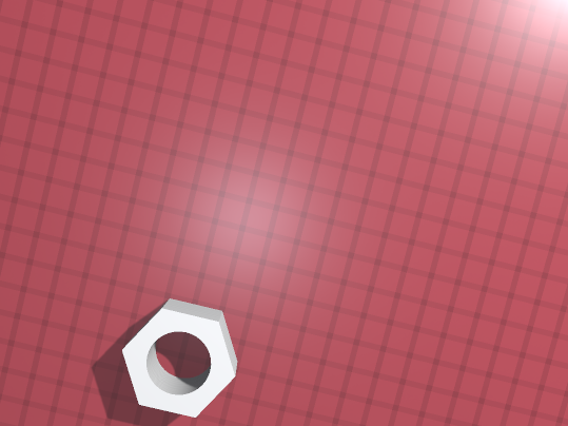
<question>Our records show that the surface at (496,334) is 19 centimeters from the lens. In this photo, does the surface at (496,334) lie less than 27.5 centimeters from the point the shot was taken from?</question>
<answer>Yes</answer>
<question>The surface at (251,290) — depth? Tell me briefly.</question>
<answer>18.7 centimeters from the camera.</answer>
